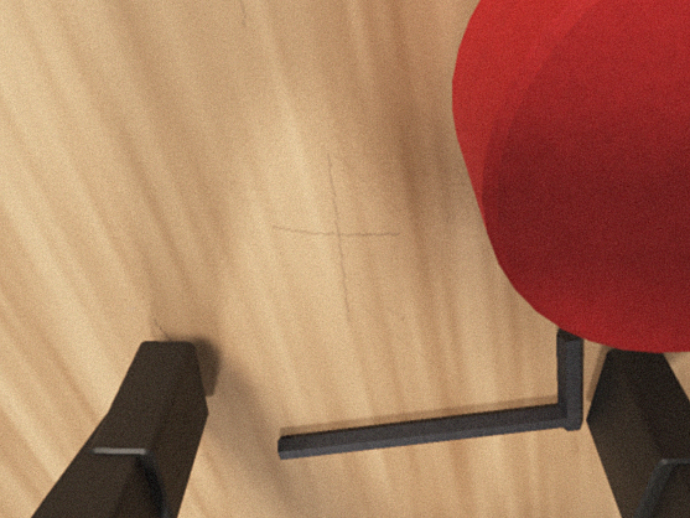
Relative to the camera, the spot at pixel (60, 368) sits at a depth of 0.12m.
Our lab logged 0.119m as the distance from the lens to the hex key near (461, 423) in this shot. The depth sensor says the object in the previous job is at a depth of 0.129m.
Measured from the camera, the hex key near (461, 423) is 0.119m away.
